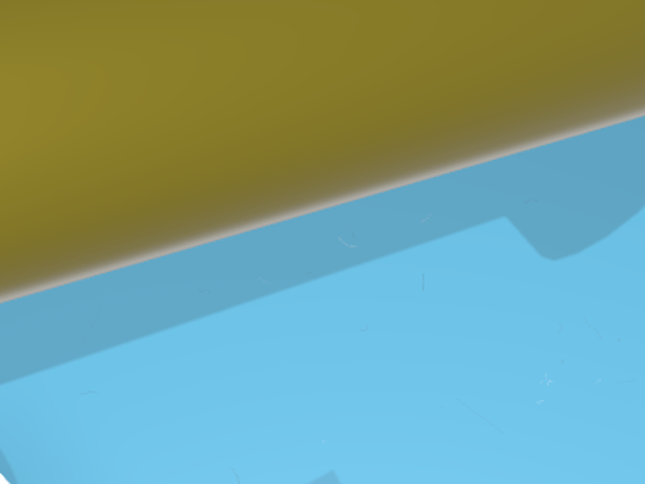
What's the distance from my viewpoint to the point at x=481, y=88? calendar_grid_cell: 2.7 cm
18.3 cm
